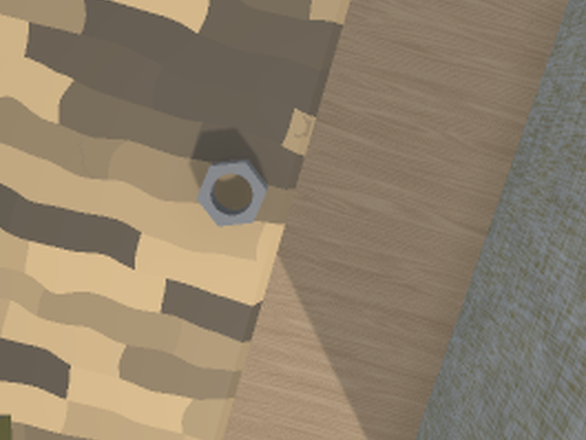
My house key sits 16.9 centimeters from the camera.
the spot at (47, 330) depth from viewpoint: 15.5 centimeters
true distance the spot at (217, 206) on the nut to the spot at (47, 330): 5 centimeters
